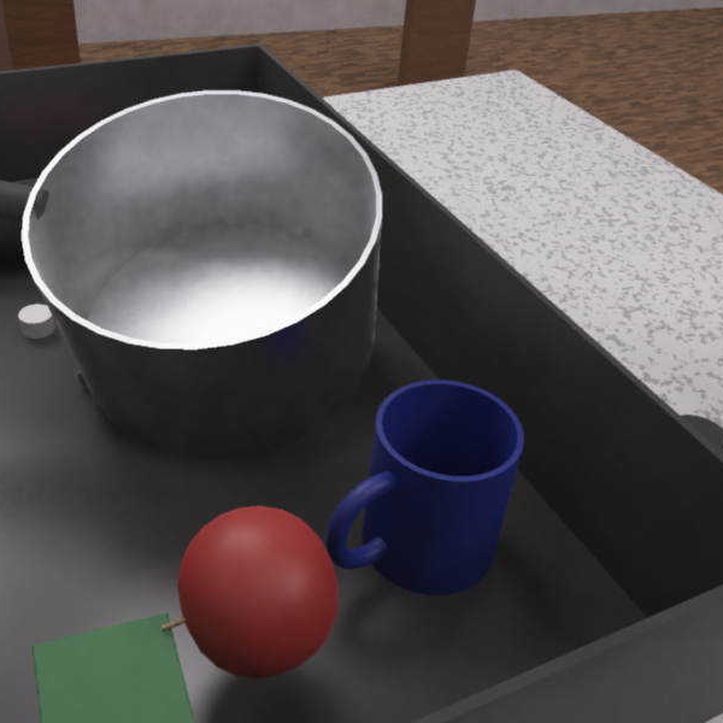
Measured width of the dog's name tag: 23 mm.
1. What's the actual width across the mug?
71 mm
